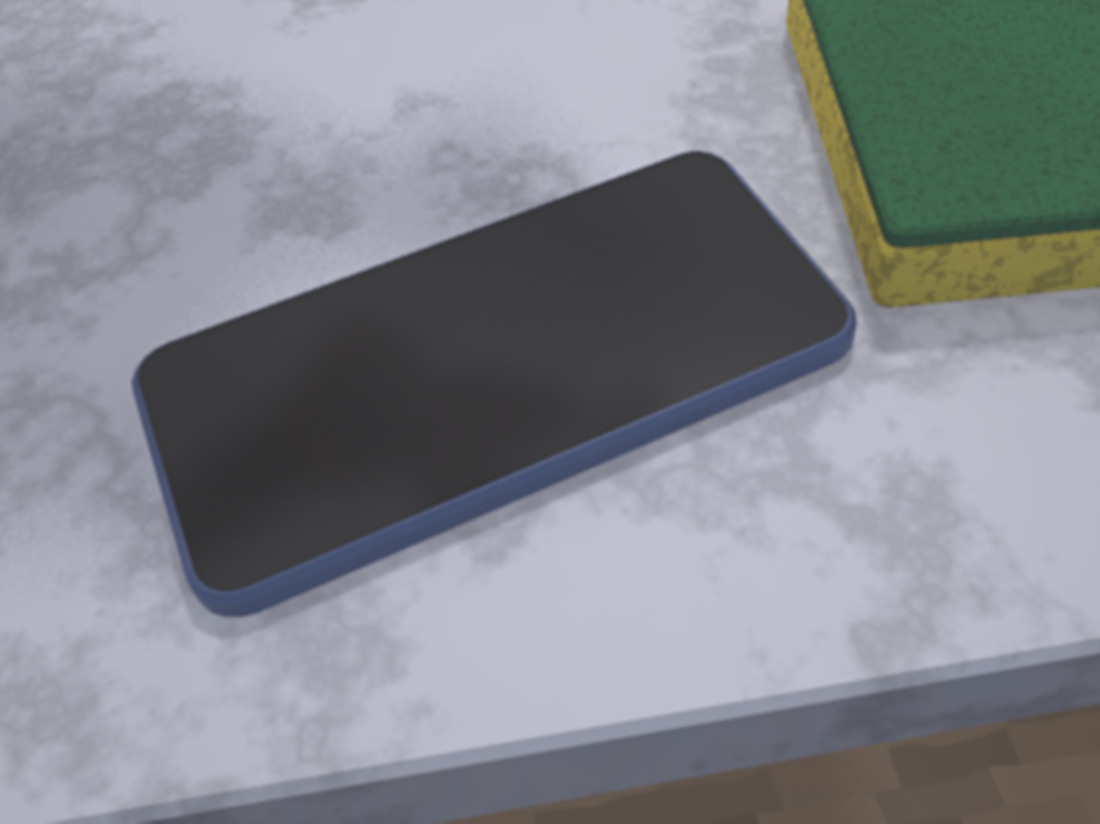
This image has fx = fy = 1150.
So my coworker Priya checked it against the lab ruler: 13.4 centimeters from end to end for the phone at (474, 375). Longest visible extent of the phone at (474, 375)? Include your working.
True size = 13.4 cm, as given
So the length is 13.4 cm.
